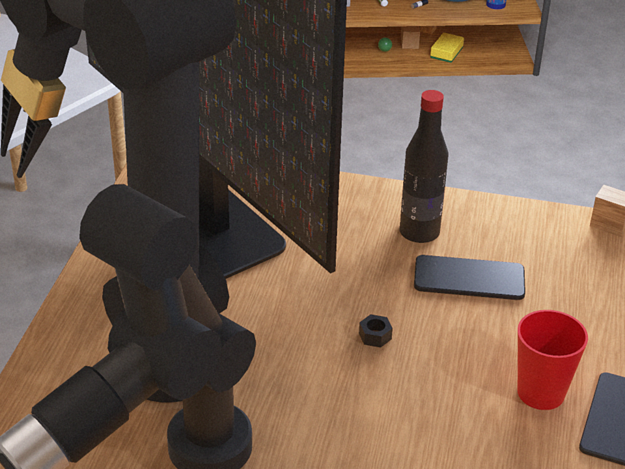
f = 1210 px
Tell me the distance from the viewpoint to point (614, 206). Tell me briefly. Depth: 175.5 centimetres.
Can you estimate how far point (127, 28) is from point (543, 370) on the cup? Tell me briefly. I'd say 64.5 centimetres.
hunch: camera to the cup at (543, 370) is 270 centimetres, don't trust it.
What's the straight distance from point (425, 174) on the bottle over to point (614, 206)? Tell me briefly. They're about 29.3 centimetres apart.
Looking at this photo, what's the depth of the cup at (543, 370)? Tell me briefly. 144.8 centimetres.
